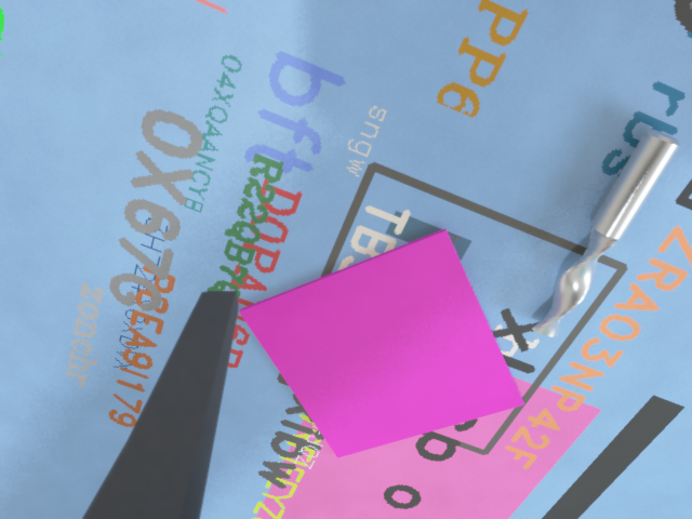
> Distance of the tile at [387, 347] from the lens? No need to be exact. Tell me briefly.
The distance between the lens and the tile at [387, 347] is 9 in.
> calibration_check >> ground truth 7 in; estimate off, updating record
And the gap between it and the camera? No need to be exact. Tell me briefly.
Relative to the camera, the tile at [387, 347] sits at a depth of 7 in.
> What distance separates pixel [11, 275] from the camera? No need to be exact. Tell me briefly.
Pixel [11, 275] is at a depth of 7 in.
